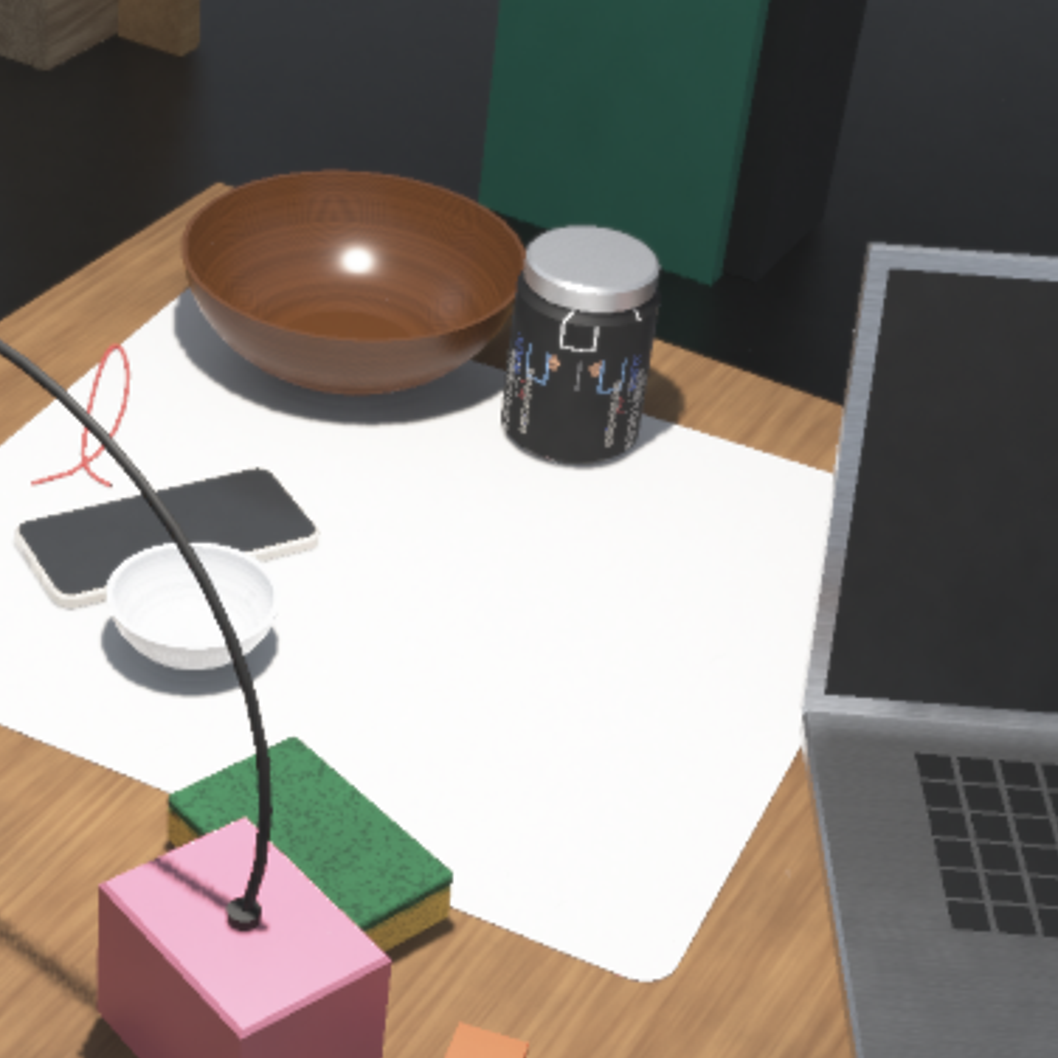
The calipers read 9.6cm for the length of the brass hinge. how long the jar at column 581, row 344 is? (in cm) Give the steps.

Distance from the camera ≈ 128.5 cm
Opposite edges: (563, 463), (597, 229)
Apparent span = √((597 − 563)² + (463 − 229)²) = 236 px
Focal length ≈ 2430 px
Physical span = distance from the camera × apparent span ÷ focal length = 128.5 × 236 ÷ 2430 = 12.5 cm
